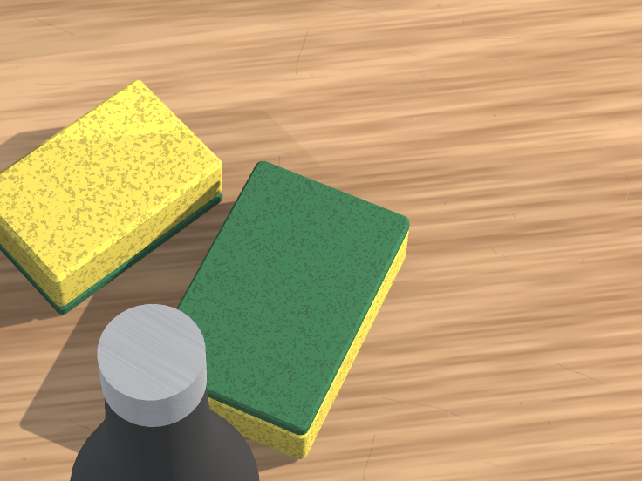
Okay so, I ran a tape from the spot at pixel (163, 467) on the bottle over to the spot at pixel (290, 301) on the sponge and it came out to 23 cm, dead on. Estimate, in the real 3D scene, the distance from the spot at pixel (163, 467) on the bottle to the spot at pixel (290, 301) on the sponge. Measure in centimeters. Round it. 23 cm
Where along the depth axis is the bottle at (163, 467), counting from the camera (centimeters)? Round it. 65 cm
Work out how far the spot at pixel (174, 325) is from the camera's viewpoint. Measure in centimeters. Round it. 62 cm
